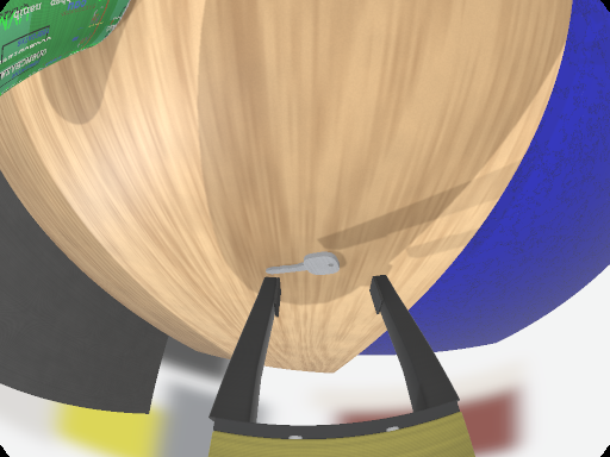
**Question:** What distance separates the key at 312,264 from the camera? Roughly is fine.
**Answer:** 16 cm

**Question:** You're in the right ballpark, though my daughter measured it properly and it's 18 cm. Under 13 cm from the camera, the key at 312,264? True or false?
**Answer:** false

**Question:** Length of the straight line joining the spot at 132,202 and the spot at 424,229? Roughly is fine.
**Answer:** 22 cm

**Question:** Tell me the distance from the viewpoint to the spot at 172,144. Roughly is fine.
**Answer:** 11 cm

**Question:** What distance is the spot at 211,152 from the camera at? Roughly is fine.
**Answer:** 11 cm

